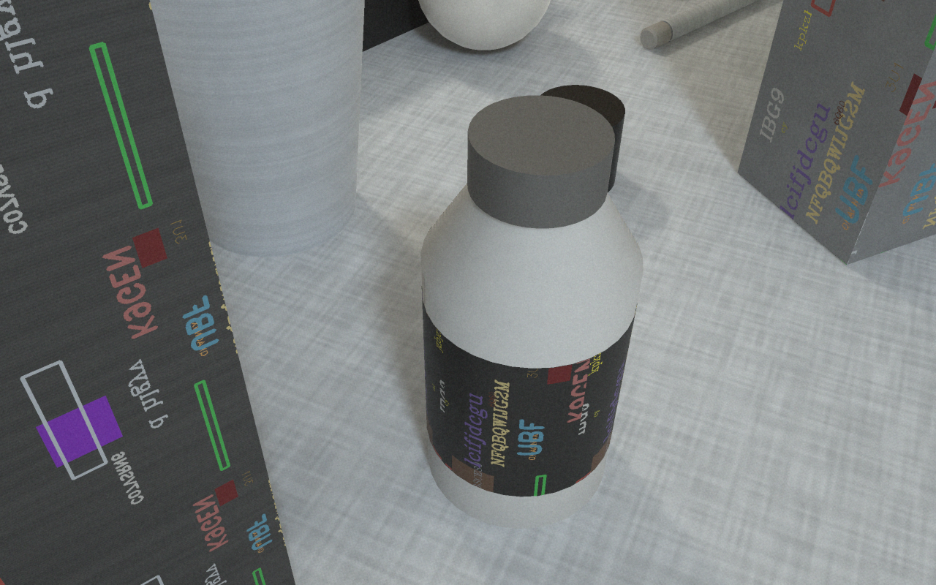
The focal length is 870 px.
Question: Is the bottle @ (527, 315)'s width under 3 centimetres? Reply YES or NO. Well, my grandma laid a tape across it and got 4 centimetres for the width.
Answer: NO.

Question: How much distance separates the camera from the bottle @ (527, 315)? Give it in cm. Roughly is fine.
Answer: 15

